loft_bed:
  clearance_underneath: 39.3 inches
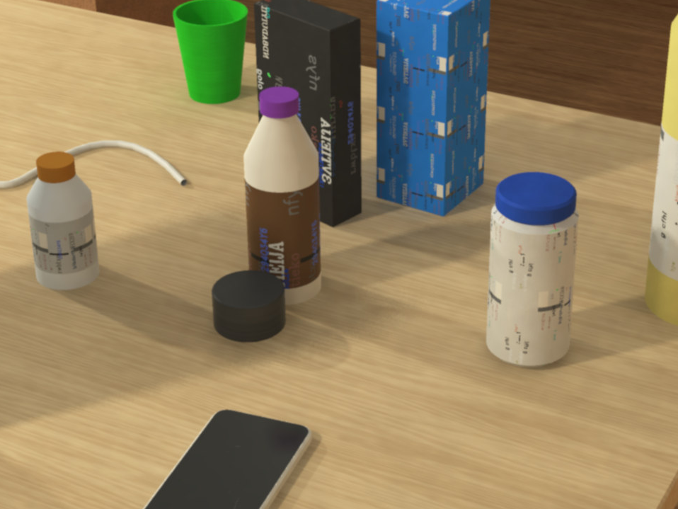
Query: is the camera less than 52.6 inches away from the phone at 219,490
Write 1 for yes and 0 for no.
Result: 1
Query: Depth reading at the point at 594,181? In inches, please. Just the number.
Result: 57.9
